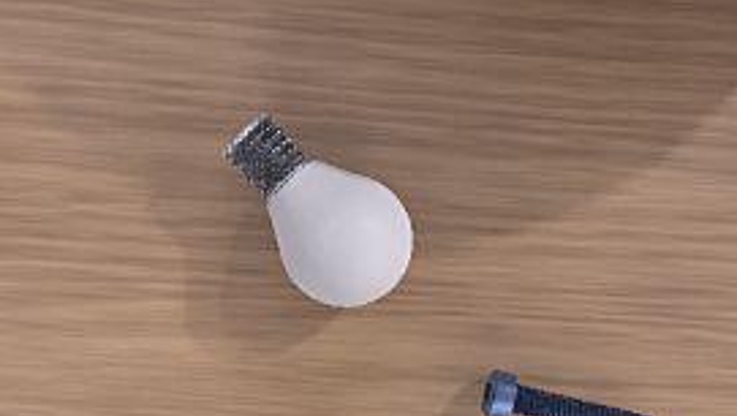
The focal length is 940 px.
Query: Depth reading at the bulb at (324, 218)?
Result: Roughly 16 cm from the viewpoint.
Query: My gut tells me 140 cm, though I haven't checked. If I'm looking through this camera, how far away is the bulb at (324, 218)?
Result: About 16 cm from the camera.
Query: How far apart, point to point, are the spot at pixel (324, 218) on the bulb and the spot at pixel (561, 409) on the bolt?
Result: Roughly 6 cm.
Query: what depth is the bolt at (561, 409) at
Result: Close to 18 cm.
